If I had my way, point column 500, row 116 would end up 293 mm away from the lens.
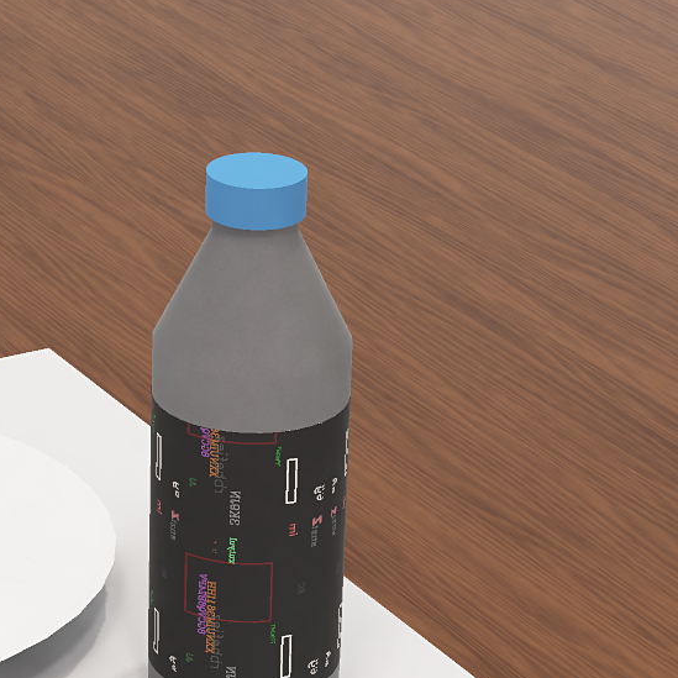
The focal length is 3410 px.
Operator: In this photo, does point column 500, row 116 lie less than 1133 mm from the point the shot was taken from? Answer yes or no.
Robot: no
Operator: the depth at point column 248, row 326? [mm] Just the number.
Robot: 1004
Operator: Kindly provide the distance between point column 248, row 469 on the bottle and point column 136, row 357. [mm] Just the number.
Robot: 2370
